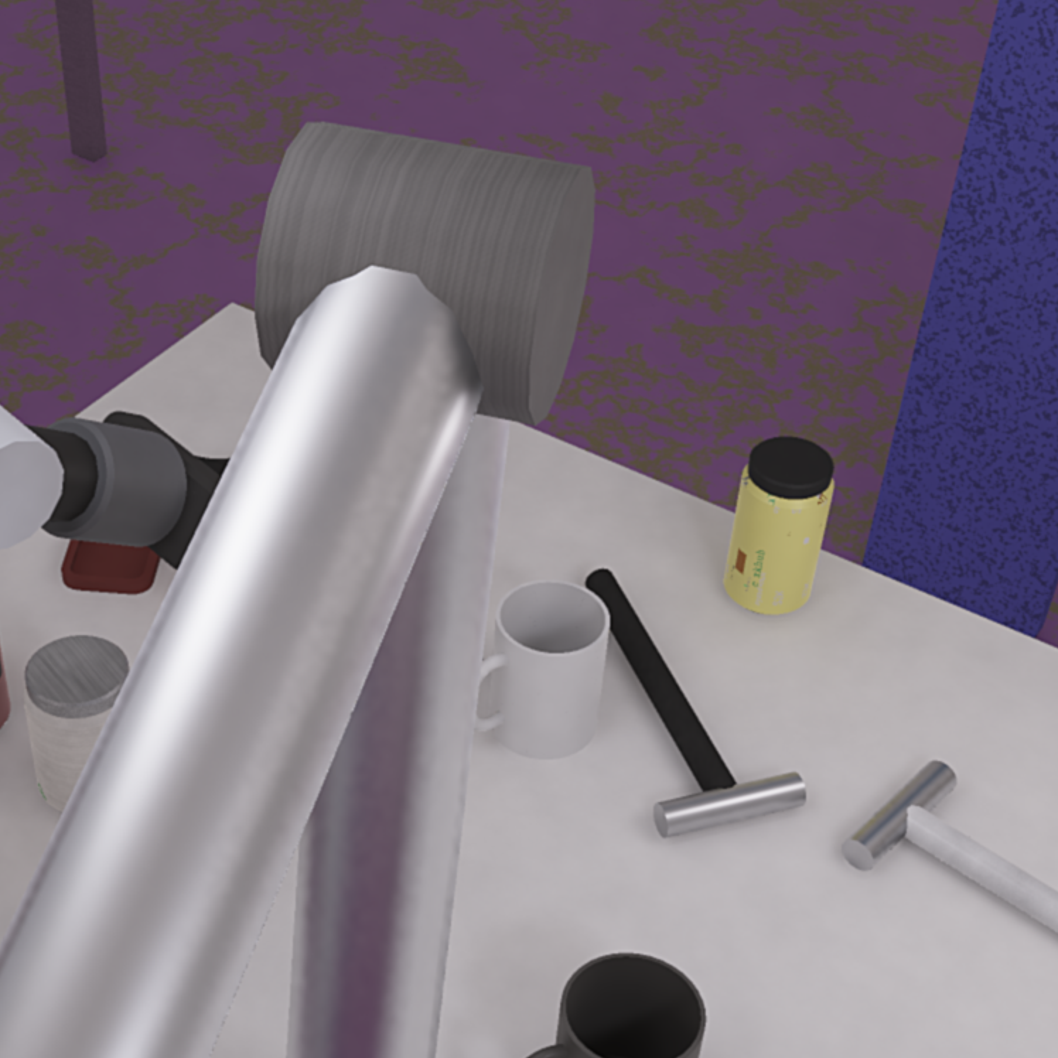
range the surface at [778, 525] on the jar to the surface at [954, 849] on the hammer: 0.3 m.
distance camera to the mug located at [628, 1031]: 1.3 m.
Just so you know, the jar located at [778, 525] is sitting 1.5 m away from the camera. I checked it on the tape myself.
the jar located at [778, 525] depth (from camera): 1.5 m.
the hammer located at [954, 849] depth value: 1.4 m.
